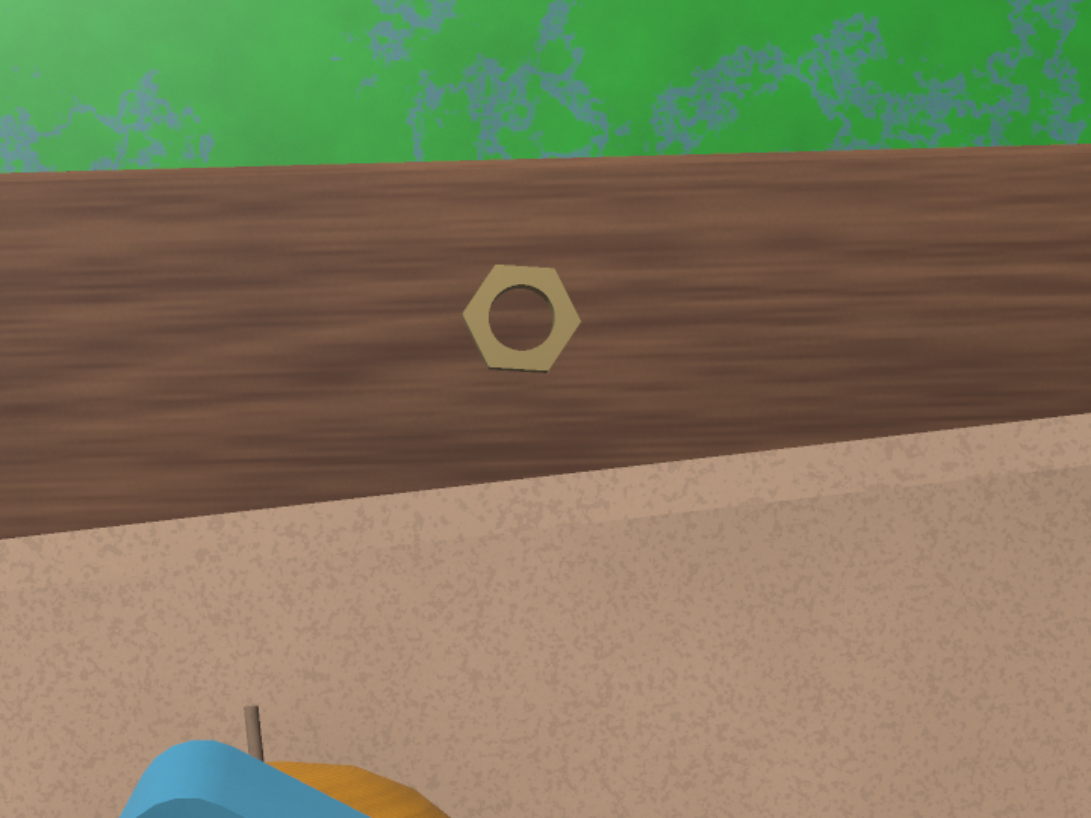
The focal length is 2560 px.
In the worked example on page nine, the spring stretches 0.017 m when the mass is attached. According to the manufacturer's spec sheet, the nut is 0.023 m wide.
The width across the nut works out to 0.023 m.
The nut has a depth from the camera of 0.574 m.
